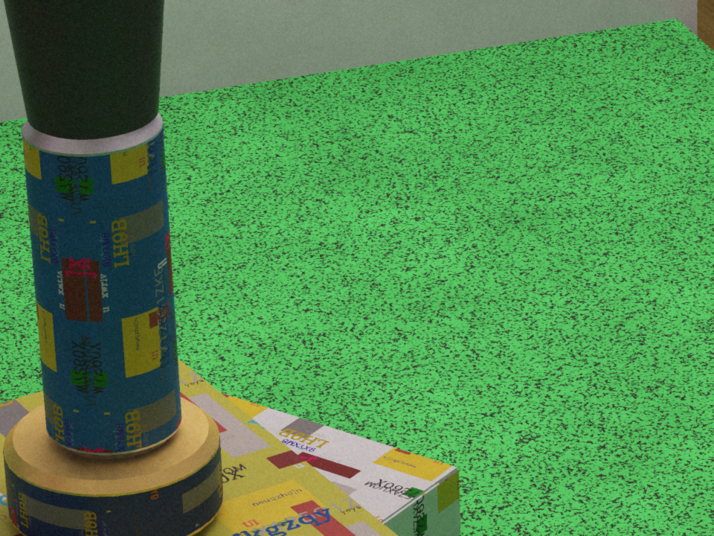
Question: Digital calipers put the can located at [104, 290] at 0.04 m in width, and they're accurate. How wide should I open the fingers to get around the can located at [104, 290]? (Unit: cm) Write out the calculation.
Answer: Real span = 4.0 cm (as stated)
There's nothing to calculate: the width is 4.0 cm.
